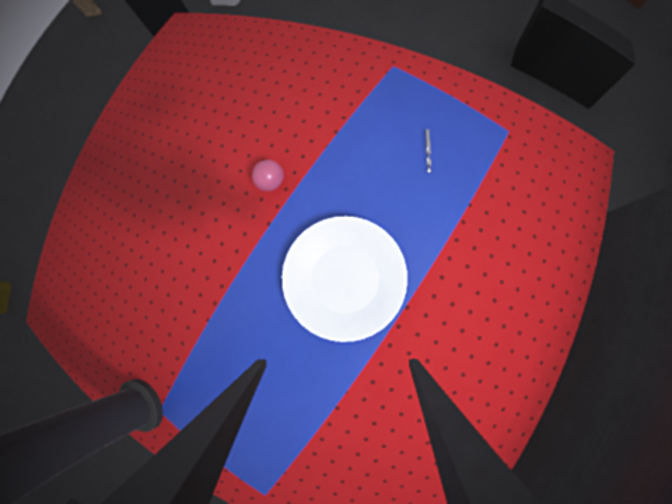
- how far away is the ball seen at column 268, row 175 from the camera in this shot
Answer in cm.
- Looks like 40.3cm.
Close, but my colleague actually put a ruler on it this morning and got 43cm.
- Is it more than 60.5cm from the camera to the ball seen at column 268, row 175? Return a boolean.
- false
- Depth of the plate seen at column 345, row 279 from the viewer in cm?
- 43.6cm.
